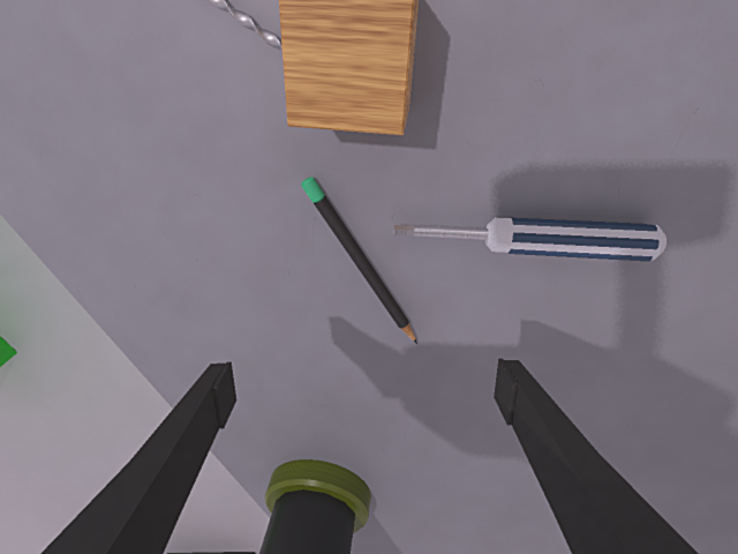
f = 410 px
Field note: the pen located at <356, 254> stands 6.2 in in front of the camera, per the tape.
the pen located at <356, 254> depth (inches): 6.2
